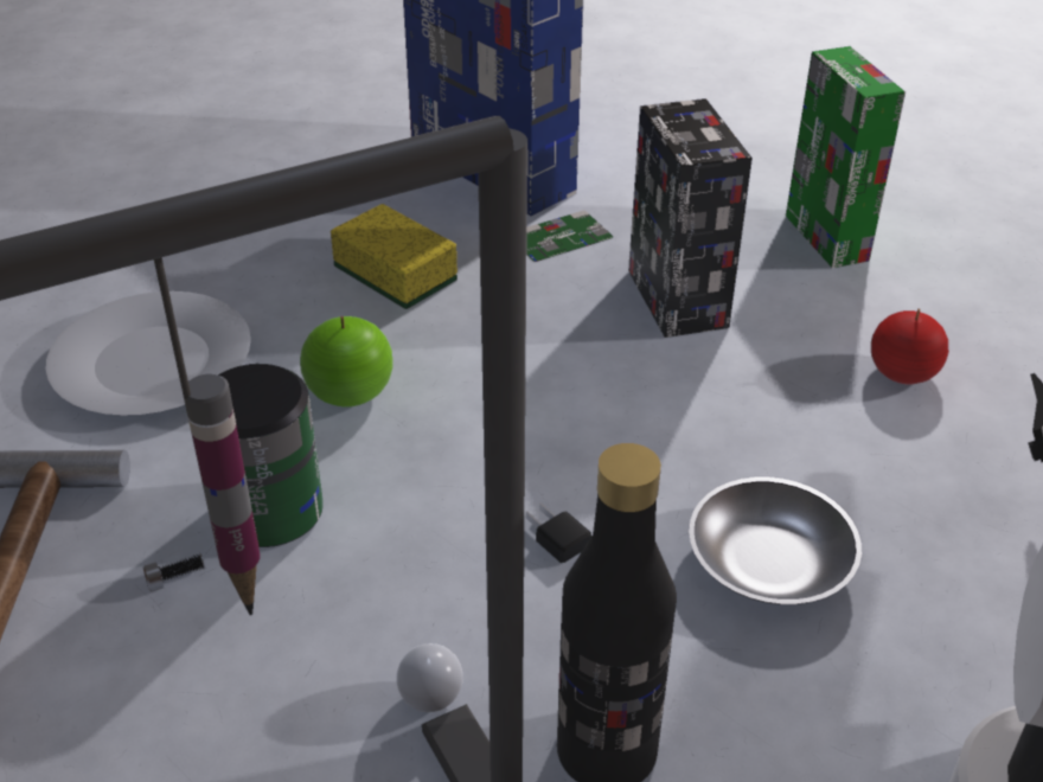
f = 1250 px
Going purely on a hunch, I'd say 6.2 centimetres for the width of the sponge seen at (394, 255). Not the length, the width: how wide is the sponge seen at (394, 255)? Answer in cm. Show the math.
Depth ≈ 109.4 cm
Edge pixels: (373, 288), (414, 220)
Apparent size = √((414 − 373)² + (288 − 220)²) = 79 px
True size = depth × apparent size ÷ focal length = 109.4 × 79 ÷ 1250 = 6.9 cm
